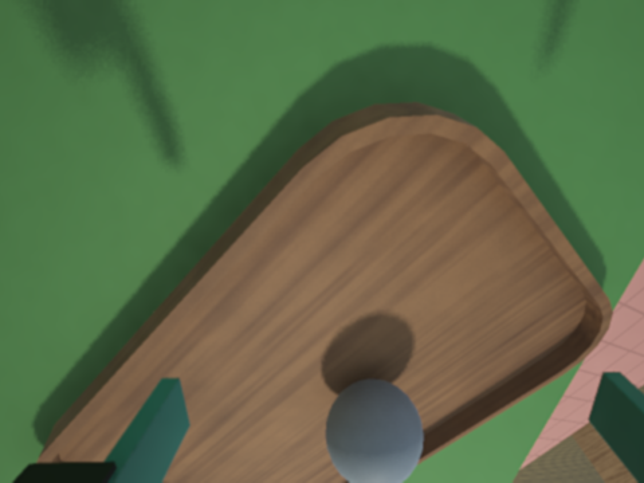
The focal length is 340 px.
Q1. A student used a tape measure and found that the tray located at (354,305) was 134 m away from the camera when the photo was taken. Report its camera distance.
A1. It looks closer to 134 mm, so I'd double-check that 134 m.

